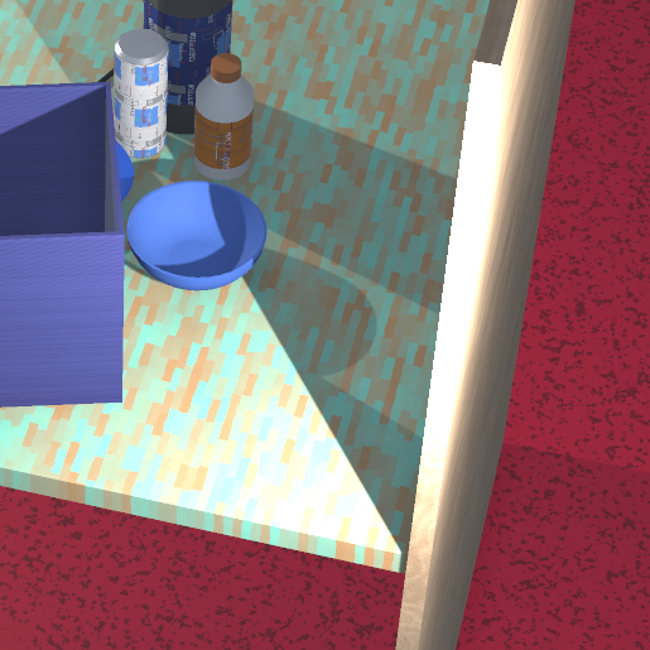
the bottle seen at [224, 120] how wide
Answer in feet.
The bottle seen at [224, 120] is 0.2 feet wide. 0.2
